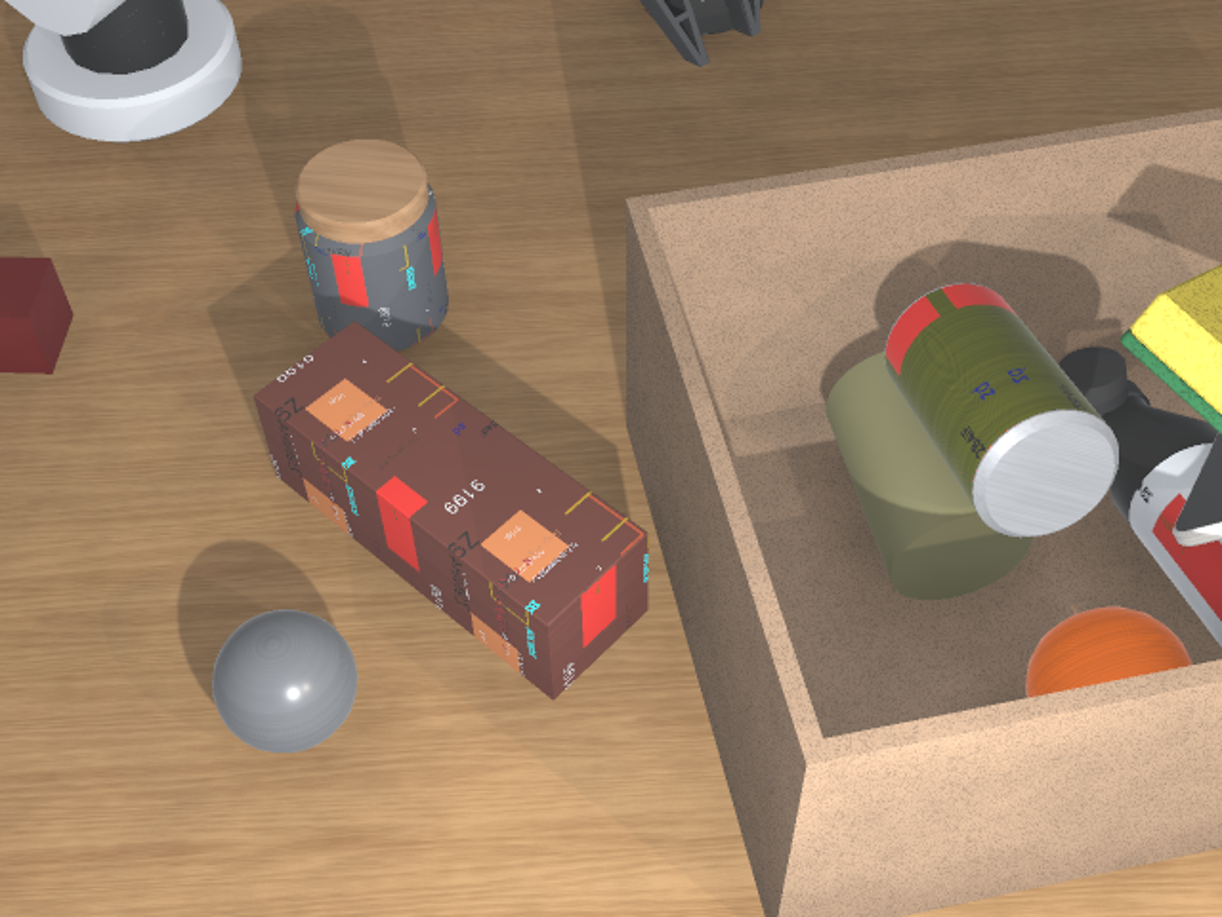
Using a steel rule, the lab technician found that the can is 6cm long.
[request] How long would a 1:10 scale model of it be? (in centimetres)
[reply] It works out to 0.6cm.
